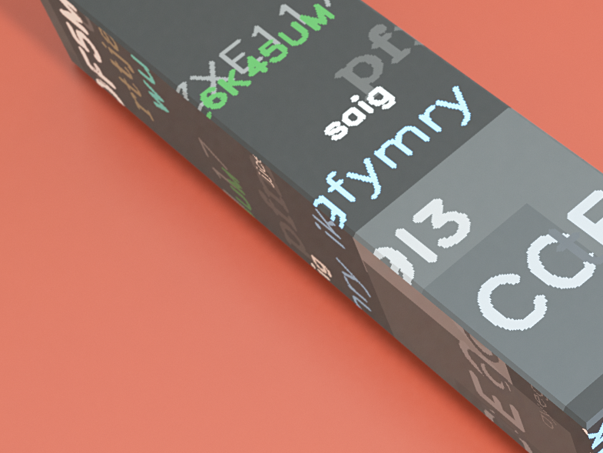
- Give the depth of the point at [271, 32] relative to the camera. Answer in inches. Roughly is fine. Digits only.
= 19
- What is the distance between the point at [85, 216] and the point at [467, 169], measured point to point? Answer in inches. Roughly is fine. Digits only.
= 4
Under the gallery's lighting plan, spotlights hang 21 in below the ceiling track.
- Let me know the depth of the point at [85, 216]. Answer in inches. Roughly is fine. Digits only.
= 20
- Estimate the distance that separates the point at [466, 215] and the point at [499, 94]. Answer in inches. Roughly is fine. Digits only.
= 3
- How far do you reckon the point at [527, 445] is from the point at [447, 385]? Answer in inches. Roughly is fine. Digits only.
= 1
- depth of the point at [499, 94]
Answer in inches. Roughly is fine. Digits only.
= 19
